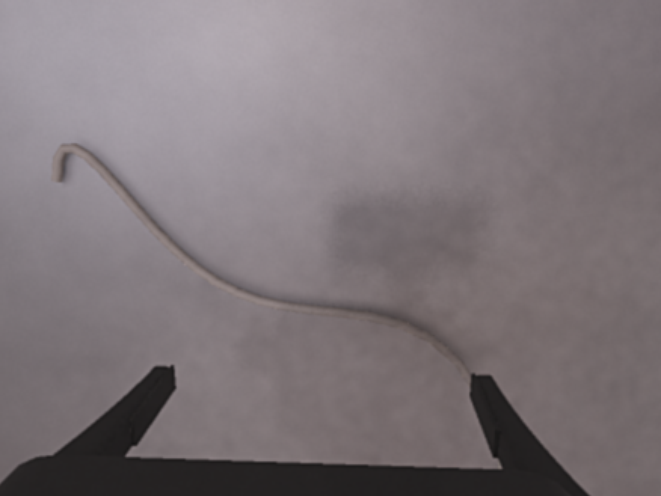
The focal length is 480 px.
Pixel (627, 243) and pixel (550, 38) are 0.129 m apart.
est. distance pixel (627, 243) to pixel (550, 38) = 0.129 m
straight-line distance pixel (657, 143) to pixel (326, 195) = 0.19 m
